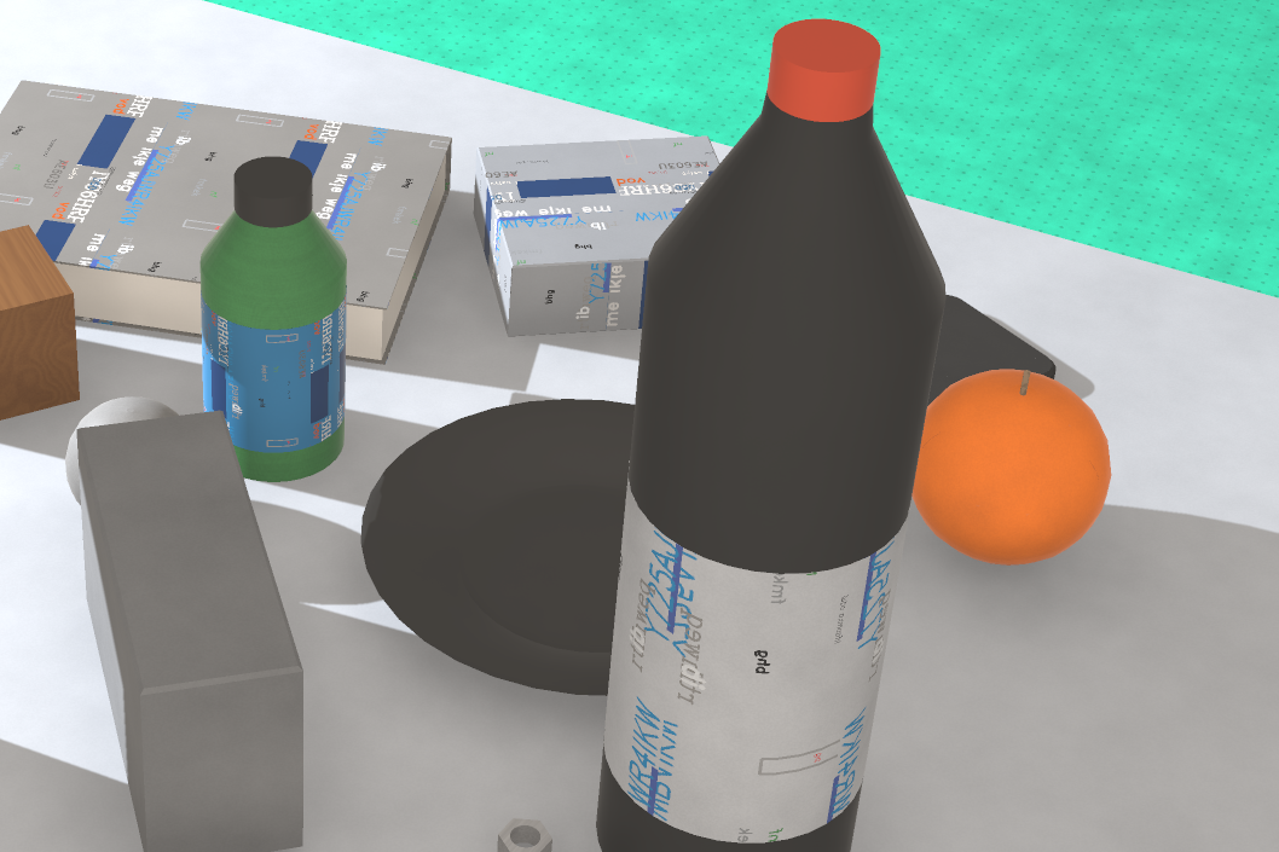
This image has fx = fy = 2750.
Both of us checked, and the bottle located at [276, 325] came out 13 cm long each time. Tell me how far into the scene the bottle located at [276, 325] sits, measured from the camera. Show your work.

Actual size ≈ 13.0 cm (given)
Edge pixels: (273, 156), (273, 481)
Size in pixels = 481 − 156 = 325 px
Distance = focal length × actual size / size in pixels = 2750 × 13.0 / 325 = 110.0 cm
